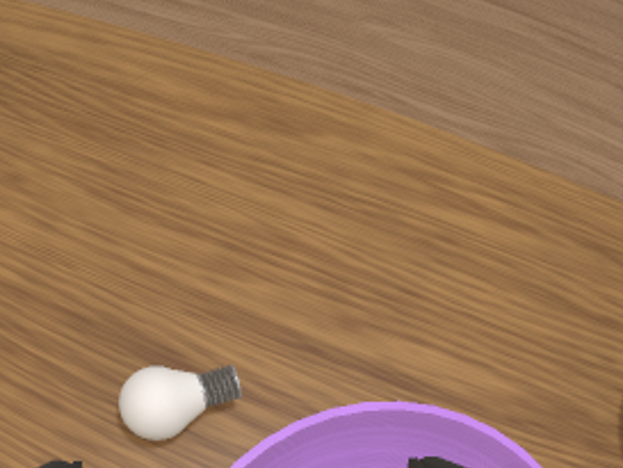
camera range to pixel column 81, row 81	33.5 cm
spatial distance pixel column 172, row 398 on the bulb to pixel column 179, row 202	11.1 cm
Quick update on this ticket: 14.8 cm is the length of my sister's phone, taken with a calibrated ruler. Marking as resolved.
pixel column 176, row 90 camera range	34 cm
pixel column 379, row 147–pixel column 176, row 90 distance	11.5 cm
